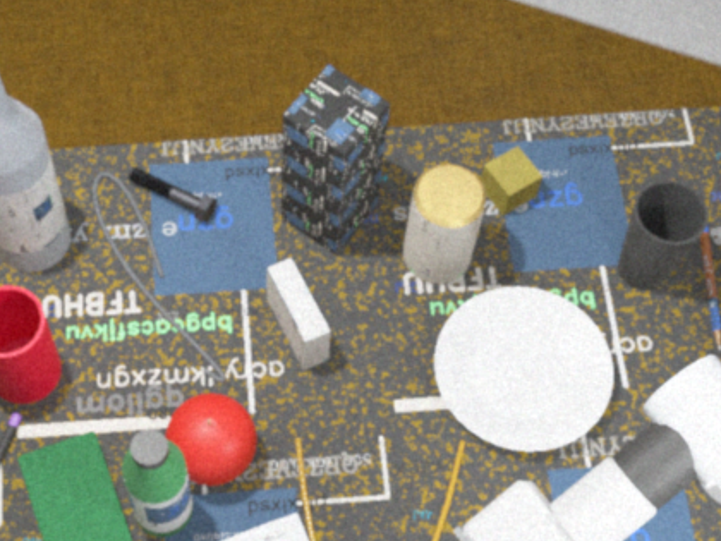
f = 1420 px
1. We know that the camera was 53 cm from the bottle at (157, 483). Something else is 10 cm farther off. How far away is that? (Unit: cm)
63 cm
